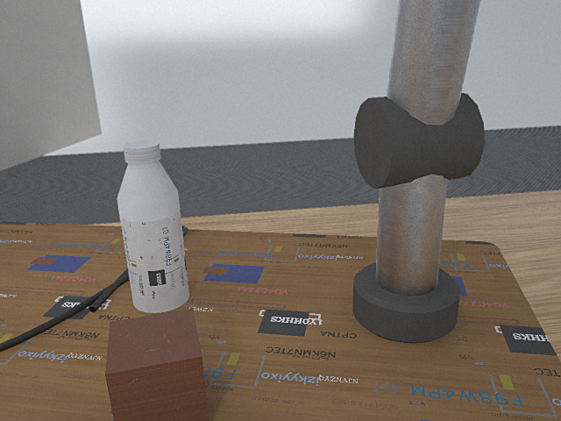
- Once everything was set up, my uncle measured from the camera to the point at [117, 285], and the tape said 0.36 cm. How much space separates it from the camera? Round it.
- That 0.36 cm doesn't fit this picture. I'd estimate 50 cm.
